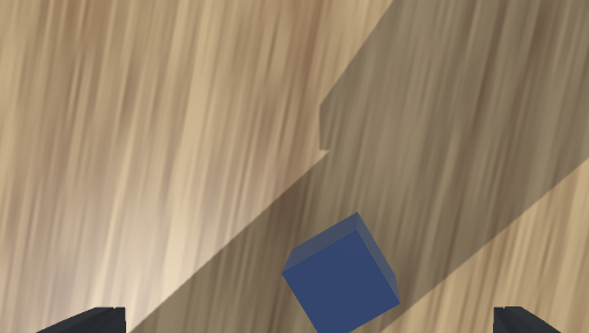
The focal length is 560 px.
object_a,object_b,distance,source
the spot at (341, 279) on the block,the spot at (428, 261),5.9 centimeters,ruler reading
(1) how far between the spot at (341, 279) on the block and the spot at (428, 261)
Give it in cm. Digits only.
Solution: 5.9
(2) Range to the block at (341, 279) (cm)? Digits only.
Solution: 25.7
